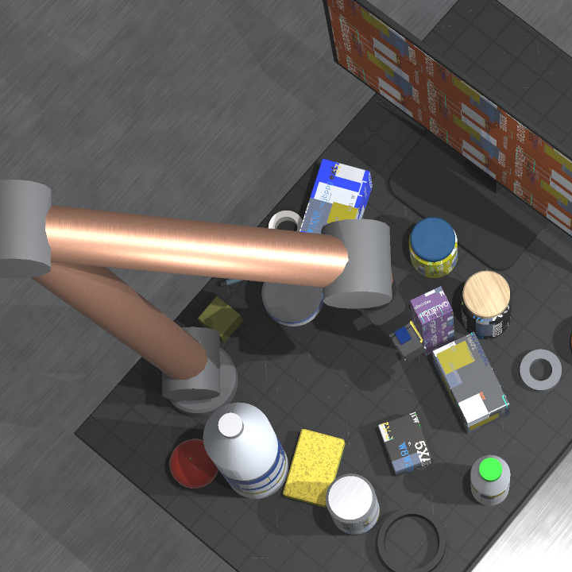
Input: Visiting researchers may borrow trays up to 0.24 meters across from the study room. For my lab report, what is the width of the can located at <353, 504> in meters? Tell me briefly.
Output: Probably around 0.06 meters.
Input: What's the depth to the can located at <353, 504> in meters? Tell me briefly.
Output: Somewhere near 2.7 meters.
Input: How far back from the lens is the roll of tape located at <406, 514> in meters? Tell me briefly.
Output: Roughly 2.8 meters from the viewpoint.
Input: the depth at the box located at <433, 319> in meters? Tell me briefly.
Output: Maybe 2.7 meters.
